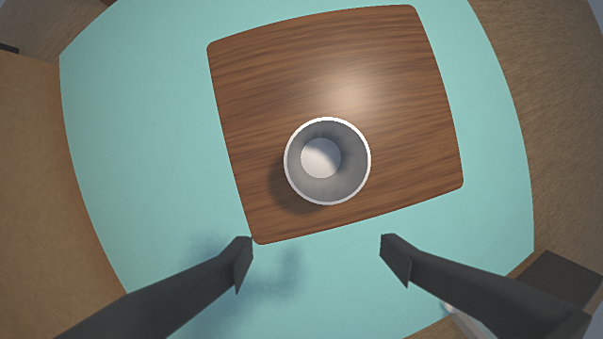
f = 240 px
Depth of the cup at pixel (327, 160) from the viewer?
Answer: 0.325 m
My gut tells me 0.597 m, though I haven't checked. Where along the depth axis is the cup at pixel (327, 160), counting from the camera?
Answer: 0.325 m
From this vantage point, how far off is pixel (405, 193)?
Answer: 0.333 m
